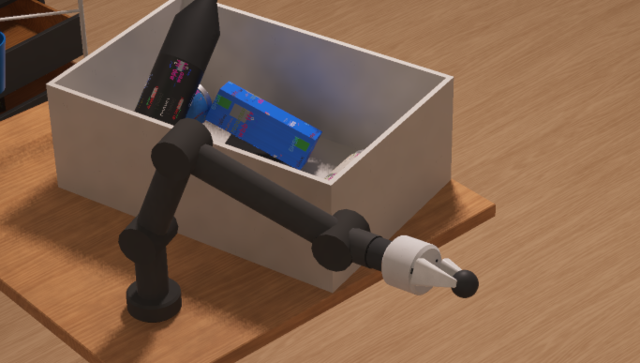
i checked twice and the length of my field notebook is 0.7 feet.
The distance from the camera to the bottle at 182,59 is 10.7 feet.
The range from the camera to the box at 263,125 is 11.1 feet.
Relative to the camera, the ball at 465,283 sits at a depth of 9.1 feet.
